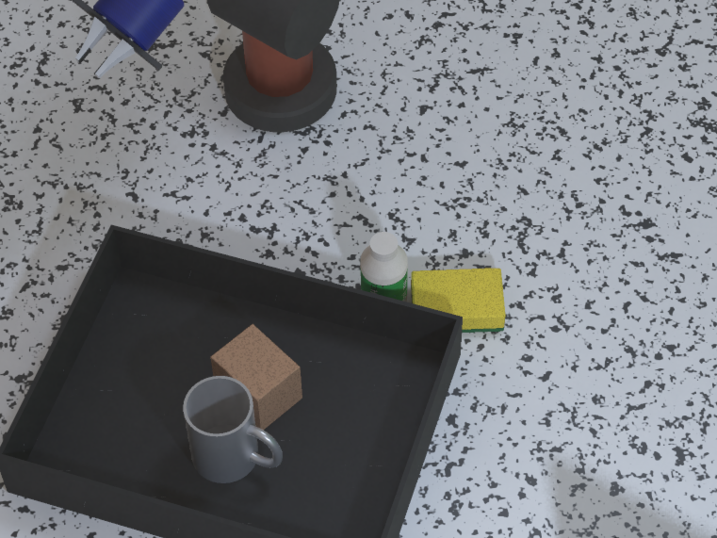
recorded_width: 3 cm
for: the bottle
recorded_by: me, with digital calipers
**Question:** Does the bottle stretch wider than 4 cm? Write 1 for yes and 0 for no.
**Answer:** 0

